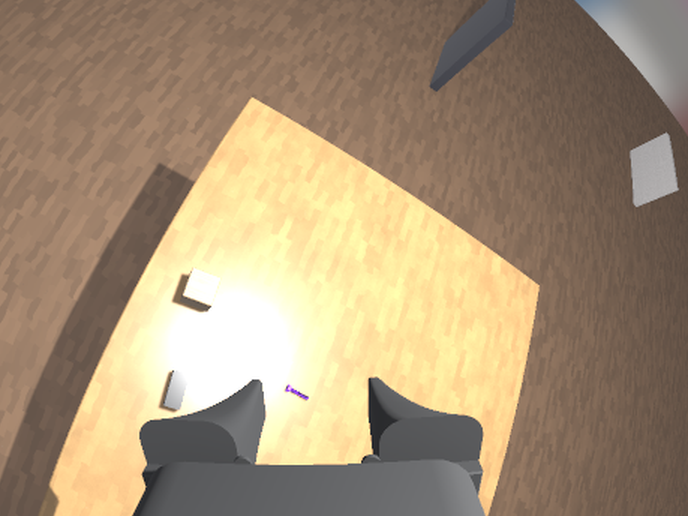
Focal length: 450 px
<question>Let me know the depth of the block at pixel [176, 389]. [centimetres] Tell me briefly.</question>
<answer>Maybe 51.4 centimetres.</answer>
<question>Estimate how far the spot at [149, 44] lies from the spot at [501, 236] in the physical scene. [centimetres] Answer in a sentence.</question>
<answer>I'd say 162.2 centimetres.</answer>
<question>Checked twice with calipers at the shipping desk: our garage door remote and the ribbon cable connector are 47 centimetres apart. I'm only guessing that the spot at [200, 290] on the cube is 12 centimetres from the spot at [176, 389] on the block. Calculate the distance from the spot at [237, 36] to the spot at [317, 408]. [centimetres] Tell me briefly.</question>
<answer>Straight line: 149.2 centimetres.</answer>
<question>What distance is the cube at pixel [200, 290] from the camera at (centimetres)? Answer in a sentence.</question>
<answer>It's about 54.6 centimetres away.</answer>
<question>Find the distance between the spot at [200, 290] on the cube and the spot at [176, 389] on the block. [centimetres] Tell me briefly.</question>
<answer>Around 12.9 centimetres, point to point.</answer>
